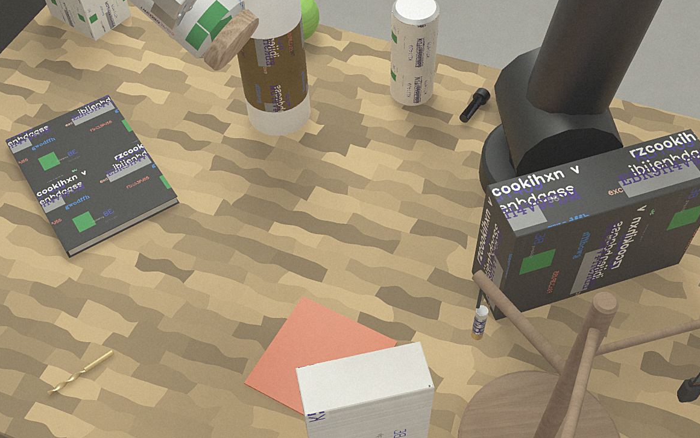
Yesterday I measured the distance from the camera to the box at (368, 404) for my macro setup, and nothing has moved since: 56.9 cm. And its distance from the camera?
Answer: 56.9 cm
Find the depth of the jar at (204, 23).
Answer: 64.8 cm
